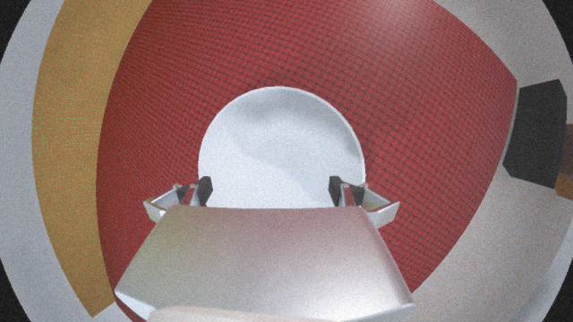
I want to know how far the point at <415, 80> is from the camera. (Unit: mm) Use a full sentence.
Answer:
The range from the camera to the point at <415, 80> is 178 mm.
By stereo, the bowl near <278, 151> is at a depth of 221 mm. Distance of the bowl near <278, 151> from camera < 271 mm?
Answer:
yes
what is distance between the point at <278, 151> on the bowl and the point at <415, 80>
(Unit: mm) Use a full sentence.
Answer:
The segment joining the point at <278, 151> on the bowl and the point at <415, 80> has a length of 194 mm.
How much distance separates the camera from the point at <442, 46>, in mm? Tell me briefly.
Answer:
The depth at the point at <442, 46> is 159 mm.
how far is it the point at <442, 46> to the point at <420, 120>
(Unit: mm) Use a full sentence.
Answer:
Between the point at <442, 46> and the point at <420, 120>, the distance is 122 mm.
